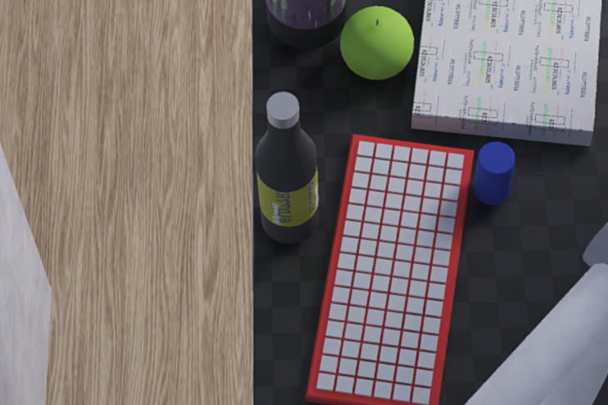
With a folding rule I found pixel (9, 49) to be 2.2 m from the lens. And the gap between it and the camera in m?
2.2 m
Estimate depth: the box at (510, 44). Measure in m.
1.41 m
